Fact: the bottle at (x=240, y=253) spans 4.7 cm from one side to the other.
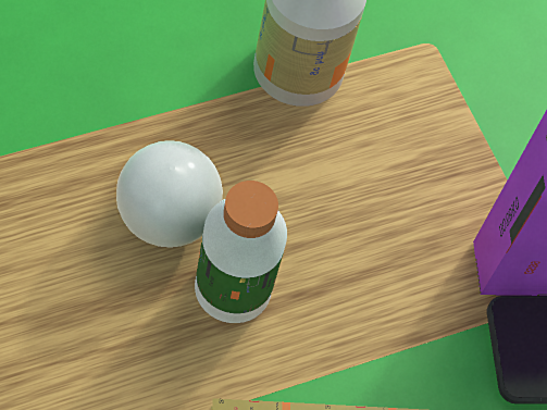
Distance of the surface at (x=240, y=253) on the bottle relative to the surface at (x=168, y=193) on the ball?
about 7 cm
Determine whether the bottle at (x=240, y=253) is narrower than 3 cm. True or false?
false
